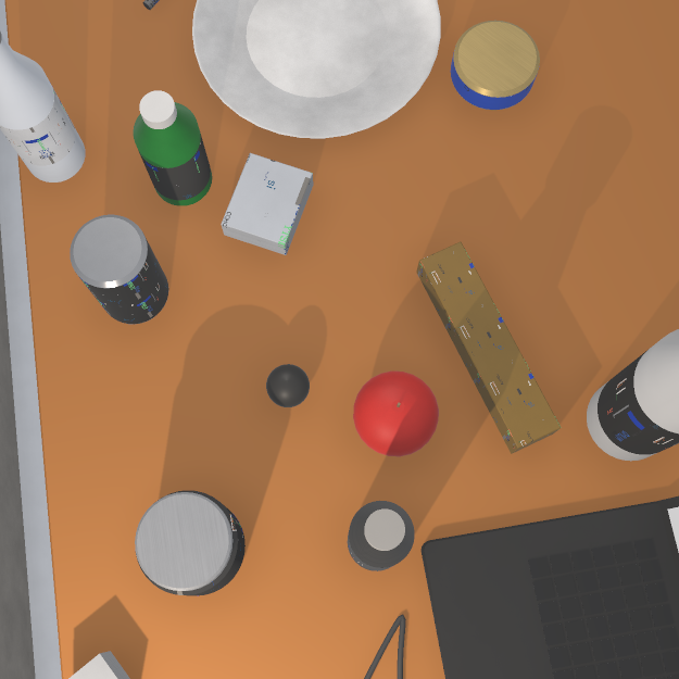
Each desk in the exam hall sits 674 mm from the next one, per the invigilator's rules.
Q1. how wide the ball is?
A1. about 38 mm

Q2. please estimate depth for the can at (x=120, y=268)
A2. about 835 mm

